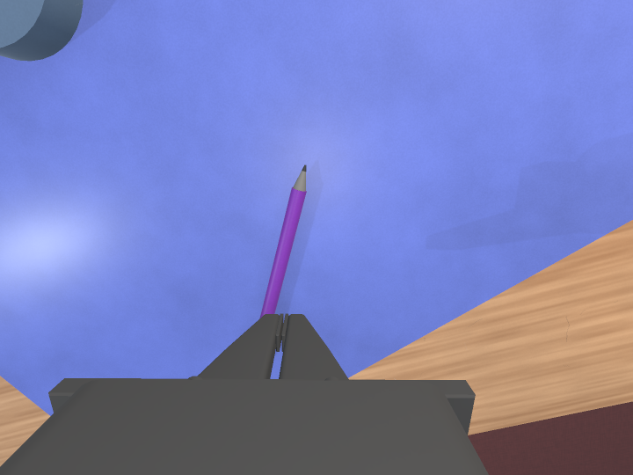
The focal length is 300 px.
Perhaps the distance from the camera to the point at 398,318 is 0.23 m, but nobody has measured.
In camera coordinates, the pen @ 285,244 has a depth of 0.16 m.
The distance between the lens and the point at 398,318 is 0.19 m.
